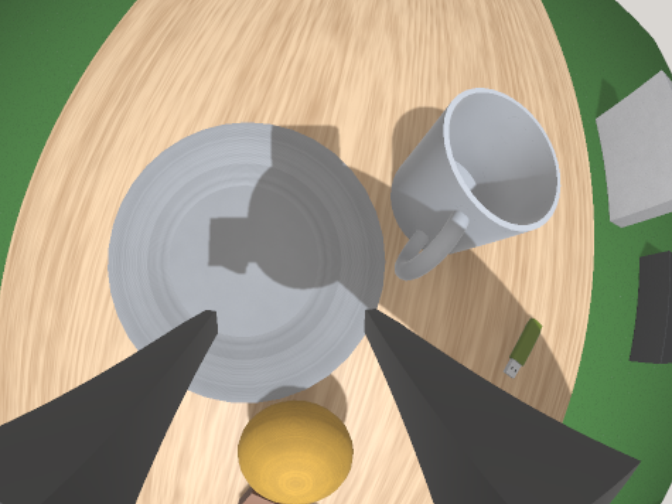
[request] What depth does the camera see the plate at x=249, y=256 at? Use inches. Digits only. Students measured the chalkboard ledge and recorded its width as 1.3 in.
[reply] 7.5
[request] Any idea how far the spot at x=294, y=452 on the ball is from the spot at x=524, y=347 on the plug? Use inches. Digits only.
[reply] 7.3
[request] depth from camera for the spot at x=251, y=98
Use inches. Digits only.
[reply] 8.2
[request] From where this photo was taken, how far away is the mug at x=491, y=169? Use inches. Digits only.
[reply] 7.7
